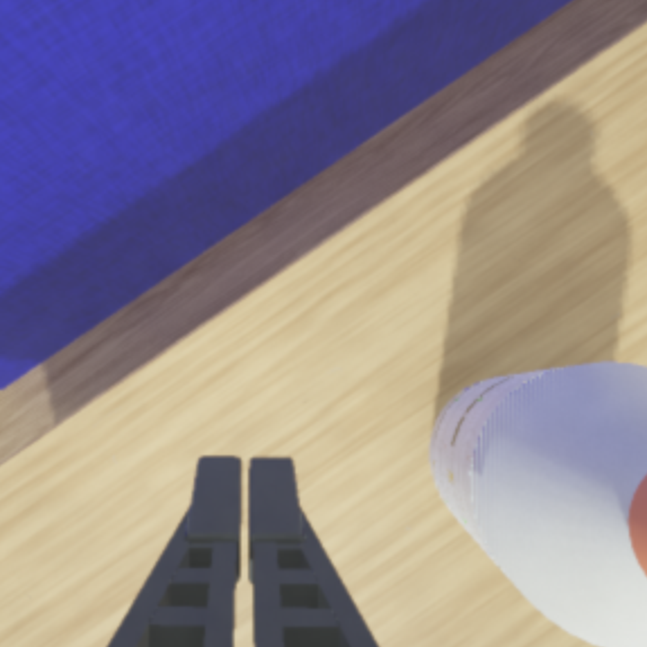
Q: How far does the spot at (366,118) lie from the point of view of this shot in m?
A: 1.149 metres
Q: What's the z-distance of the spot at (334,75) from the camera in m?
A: 0.917 metres
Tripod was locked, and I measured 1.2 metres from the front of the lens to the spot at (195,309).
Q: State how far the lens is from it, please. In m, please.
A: 1.2 metres
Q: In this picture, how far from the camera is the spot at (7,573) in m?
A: 0.313 metres
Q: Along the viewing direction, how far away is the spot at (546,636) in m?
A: 0.303 metres
